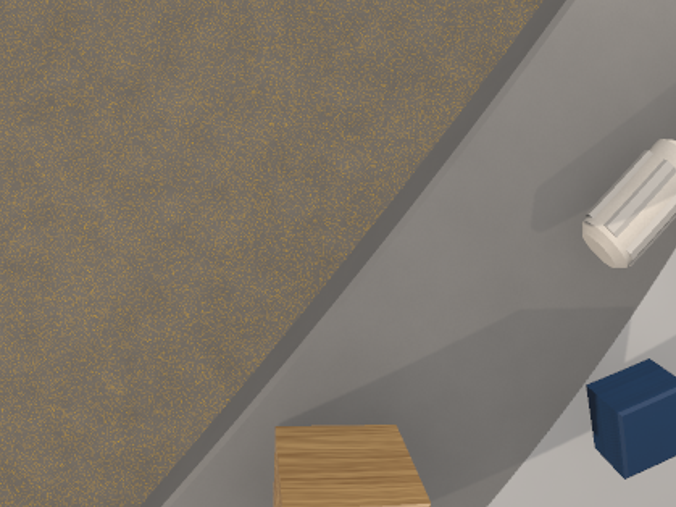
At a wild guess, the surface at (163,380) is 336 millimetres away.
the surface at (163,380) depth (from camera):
1128 millimetres
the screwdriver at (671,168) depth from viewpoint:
218 millimetres
